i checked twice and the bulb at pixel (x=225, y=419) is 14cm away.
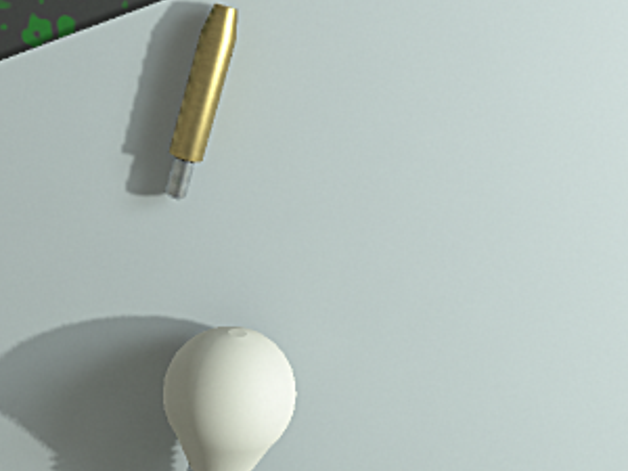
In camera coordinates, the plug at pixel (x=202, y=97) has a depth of 14.1cm.
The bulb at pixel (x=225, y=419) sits 14cm from the camera.
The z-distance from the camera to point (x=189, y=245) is 15.6cm.
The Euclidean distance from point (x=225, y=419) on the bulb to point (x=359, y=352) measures 3.4cm.
